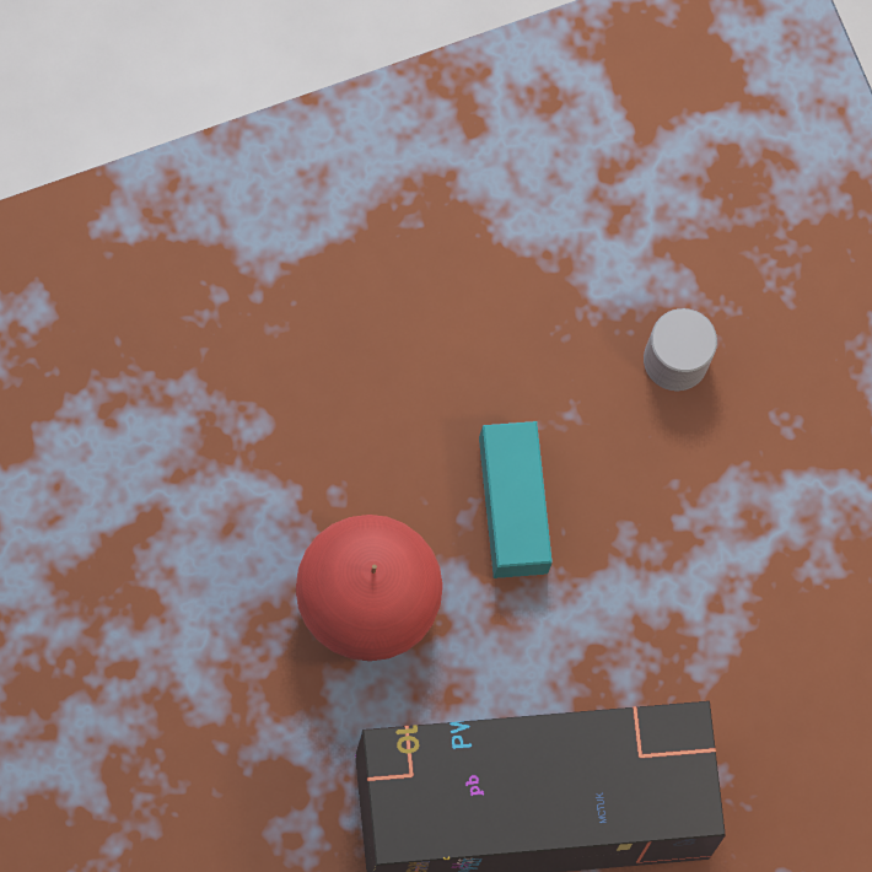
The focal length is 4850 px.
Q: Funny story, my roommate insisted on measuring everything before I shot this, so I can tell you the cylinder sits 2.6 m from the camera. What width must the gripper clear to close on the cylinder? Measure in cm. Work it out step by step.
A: Distance = 260.0 cm (your figure)
Edges: (649, 336), (710, 363)
Span in the image = √((710 − 649)² + (363 − 336)²) = 67 px
Real span = distance × span in the image ÷ focal length = 260.0 × 67 ÷ 4850 = 3.6 cm
